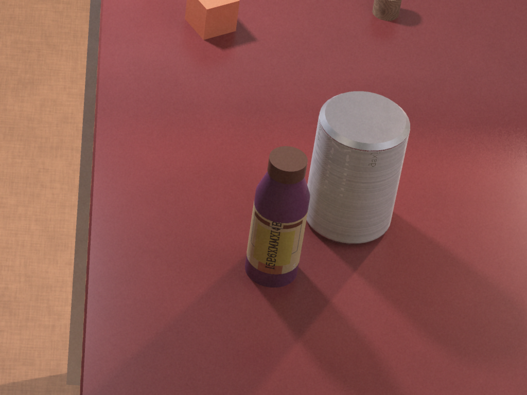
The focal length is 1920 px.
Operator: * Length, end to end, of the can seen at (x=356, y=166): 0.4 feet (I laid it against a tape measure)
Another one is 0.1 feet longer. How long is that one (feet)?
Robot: 0.5 feet
